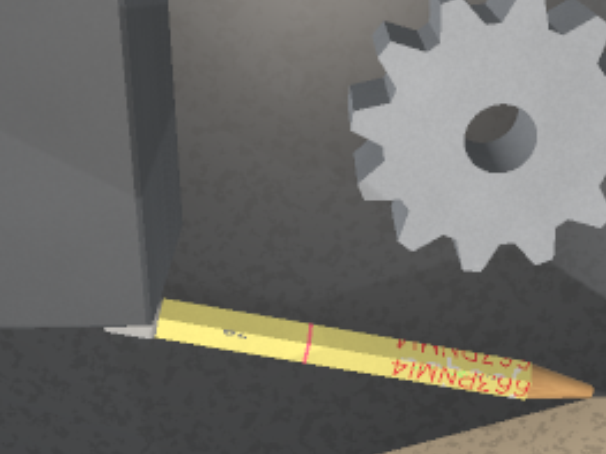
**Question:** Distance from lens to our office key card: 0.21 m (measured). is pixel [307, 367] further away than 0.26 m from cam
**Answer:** no

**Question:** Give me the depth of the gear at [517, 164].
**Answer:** The depth is 0.166 m.

